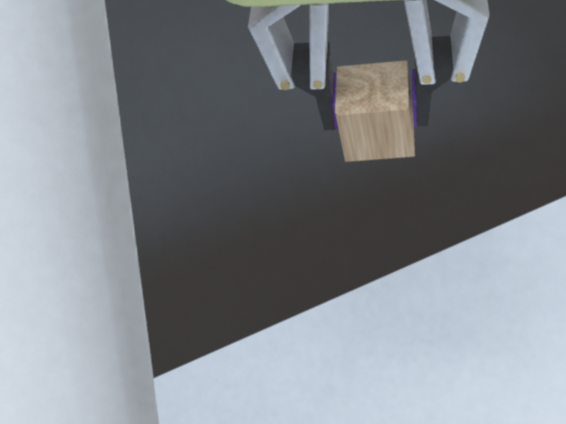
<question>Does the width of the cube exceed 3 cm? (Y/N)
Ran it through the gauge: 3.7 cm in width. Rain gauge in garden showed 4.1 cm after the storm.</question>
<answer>Y</answer>
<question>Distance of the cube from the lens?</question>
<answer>43.1 cm</answer>
